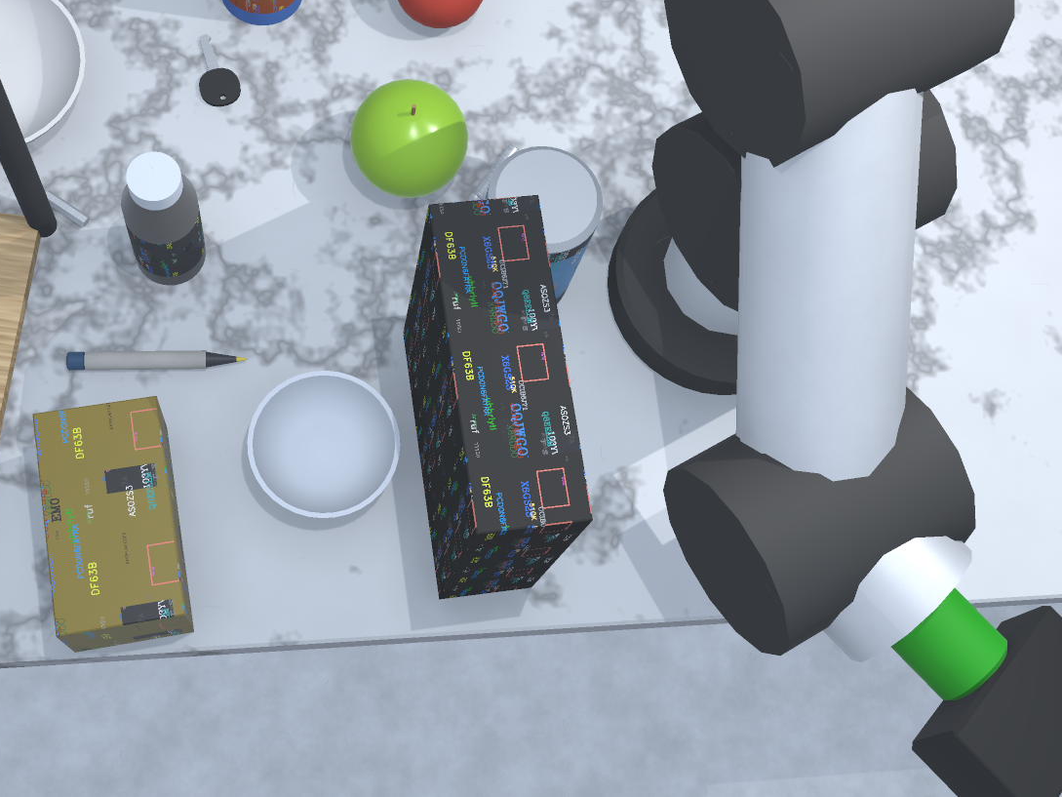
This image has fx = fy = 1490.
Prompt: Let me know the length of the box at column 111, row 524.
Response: 134 mm end to end.

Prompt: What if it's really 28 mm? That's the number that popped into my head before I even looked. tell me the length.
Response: About 134 mm, I think.

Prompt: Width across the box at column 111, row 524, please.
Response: Around 71 mm, I'd say.

